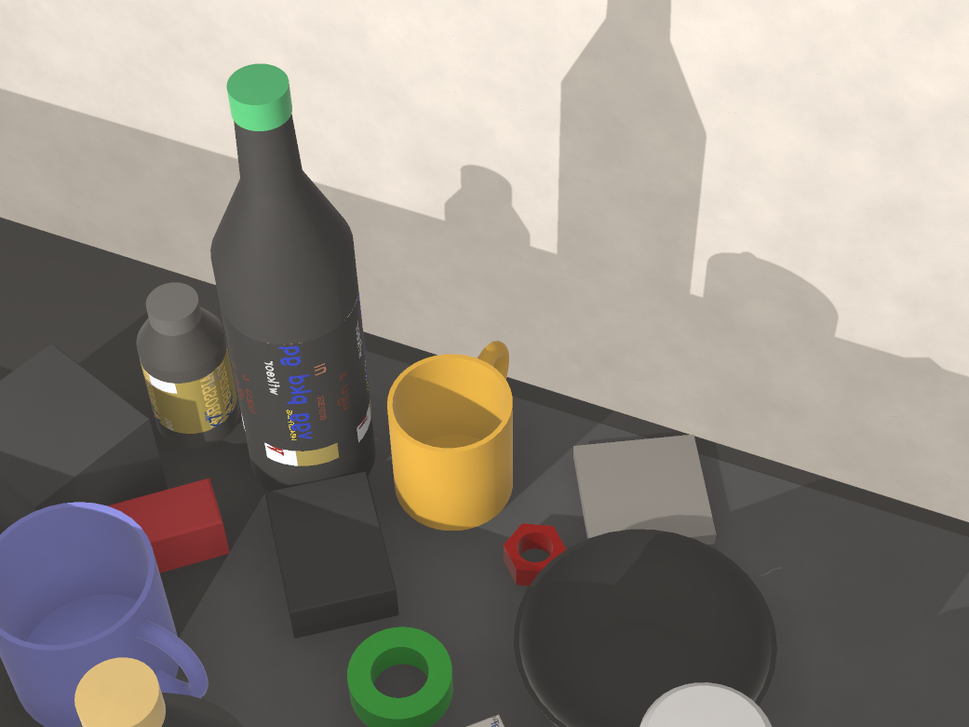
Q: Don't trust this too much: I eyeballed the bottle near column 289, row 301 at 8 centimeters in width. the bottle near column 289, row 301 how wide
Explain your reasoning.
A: Depth ≈ 95.1 cm
Endpoints: (216, 284), (355, 262)
Size in pixels = √((355 - 216)² + (284 - 262)²) = 141 px
Focal length ≈ 1800 px
True size = depth · size in pixels / focal length = 95.1 · 141 / 1800 = 7.4 cm
